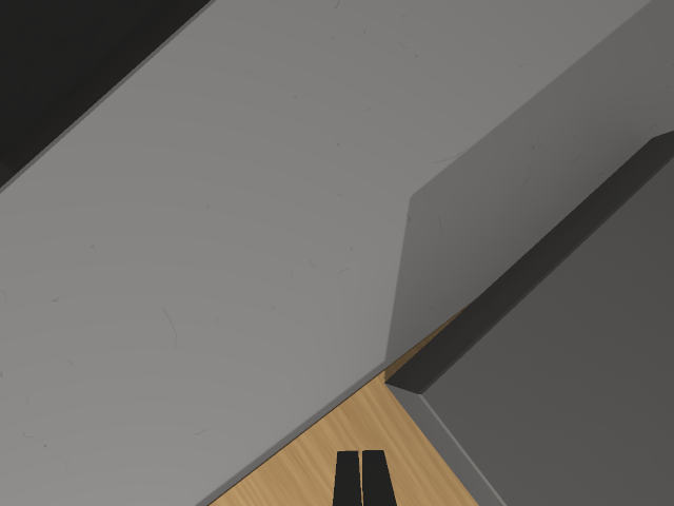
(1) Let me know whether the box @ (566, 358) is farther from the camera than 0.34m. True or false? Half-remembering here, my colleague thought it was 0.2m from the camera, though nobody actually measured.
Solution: False.
